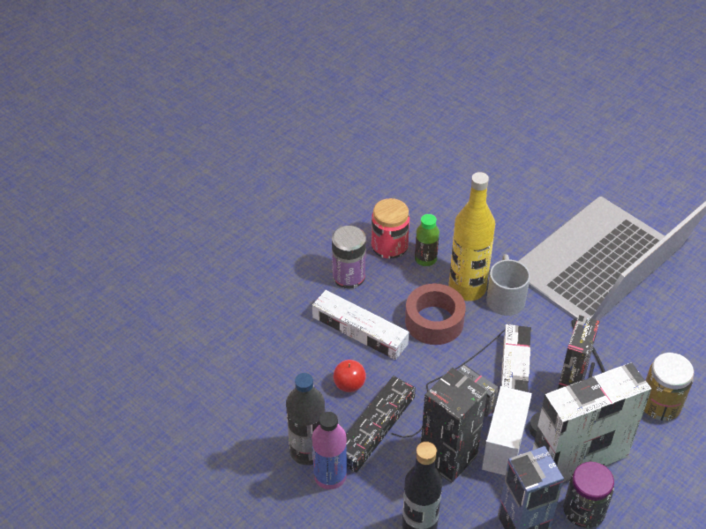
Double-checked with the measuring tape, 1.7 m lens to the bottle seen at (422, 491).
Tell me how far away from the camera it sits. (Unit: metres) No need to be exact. It's 1.7 m, as stated.
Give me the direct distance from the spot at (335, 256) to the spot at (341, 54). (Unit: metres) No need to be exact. 0.7 m
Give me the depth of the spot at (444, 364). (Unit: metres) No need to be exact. That's 2 m.
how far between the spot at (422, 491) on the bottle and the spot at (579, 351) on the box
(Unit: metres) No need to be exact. It comes to 0.4 m.
